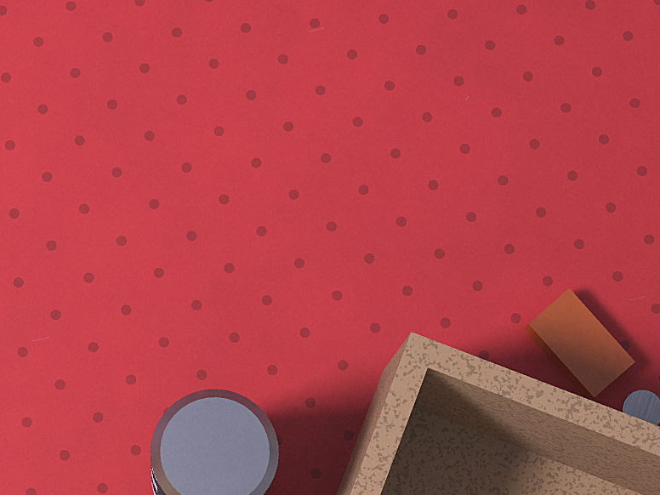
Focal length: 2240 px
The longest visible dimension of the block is 4.6 cm.
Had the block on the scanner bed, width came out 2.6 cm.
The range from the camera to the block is 95.2 cm.
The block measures 2.6 cm across.
